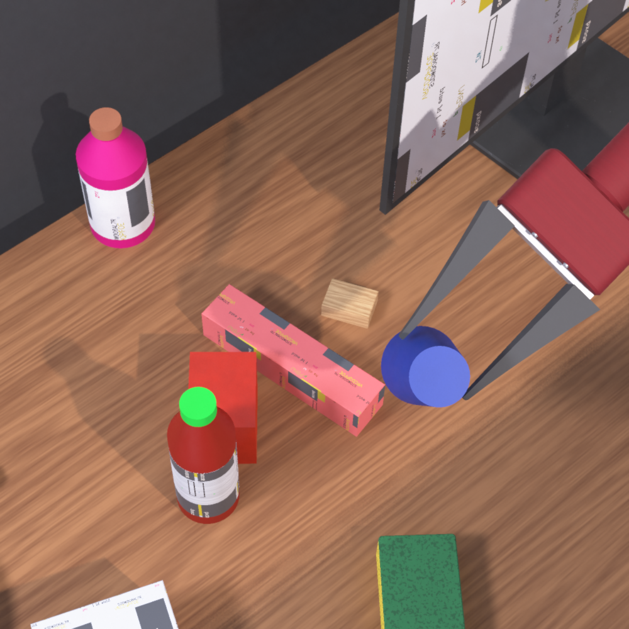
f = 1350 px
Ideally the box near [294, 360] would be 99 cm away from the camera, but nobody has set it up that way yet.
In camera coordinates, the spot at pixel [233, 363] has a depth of 123 cm.
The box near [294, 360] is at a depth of 127 cm.
